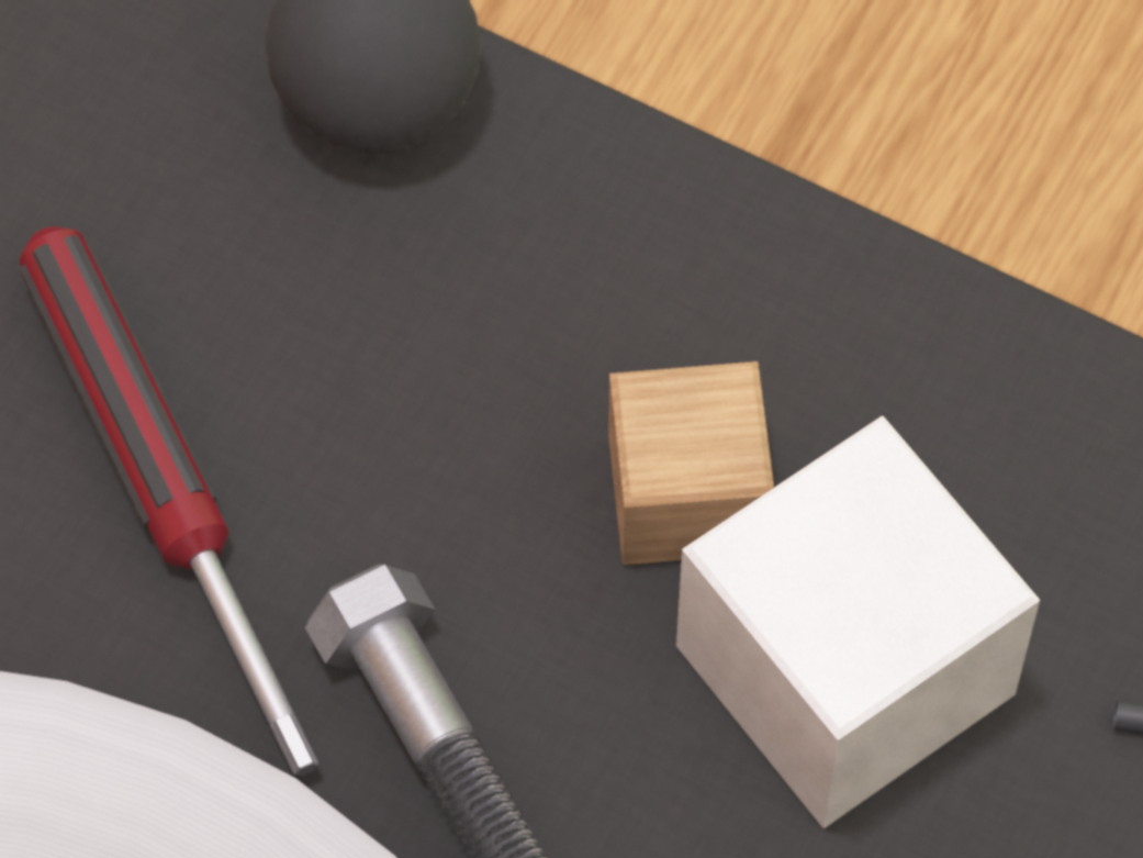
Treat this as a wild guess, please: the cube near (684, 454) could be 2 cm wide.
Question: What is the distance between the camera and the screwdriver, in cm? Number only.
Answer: 71

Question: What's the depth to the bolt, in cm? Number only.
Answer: 68

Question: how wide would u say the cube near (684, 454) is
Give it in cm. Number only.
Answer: 3

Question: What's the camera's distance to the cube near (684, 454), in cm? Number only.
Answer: 69

